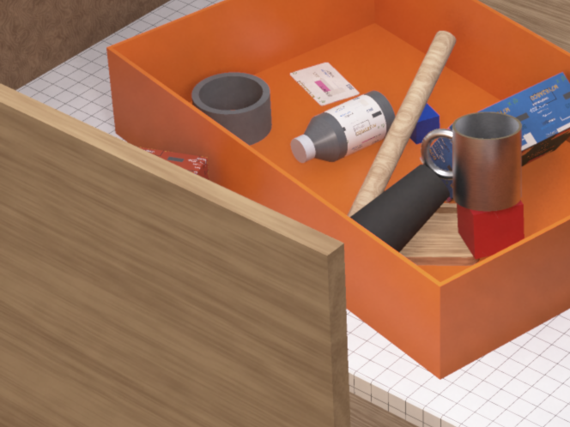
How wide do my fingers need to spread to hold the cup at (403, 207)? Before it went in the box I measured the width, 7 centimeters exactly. 7 centimeters
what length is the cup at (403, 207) approx. 12 centimeters
